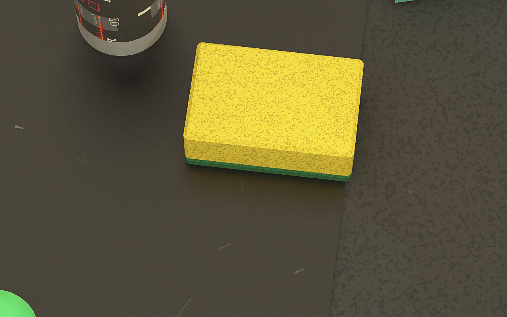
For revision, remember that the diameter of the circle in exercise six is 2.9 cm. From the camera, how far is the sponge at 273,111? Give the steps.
True span ≈ 8.6 cm
Opposite edges: (188, 102), (357, 121)
Span in the image = √((357 − 188)² + (121 − 102)²) = 170 px
Focal length ≈ 1700 px
Depth = focal length × true span ÷ span in the image = 1700 × 8.6 ÷ 170 = 86.0 cm
